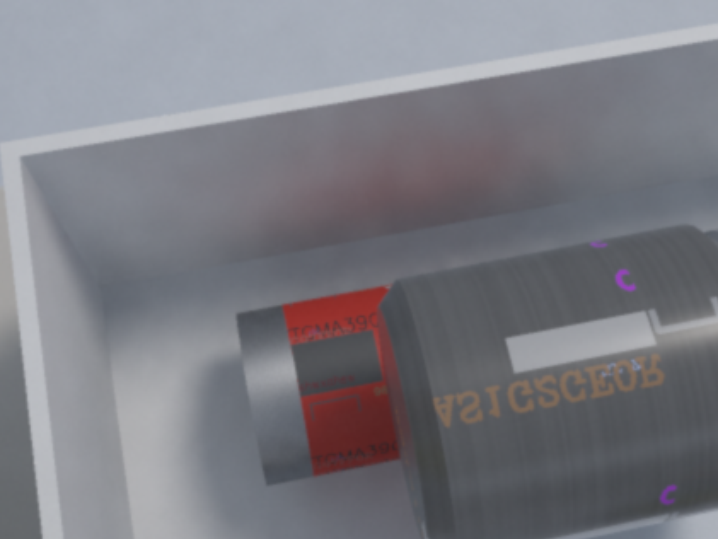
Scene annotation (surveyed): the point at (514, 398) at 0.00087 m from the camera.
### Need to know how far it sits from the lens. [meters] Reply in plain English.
About 0.268 m, going by the photo. Is 0.00087 m a typo?

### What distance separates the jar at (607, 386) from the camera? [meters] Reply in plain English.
Estimated at 0.269 m.

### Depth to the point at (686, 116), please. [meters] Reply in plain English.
Approximately 0.38 m.

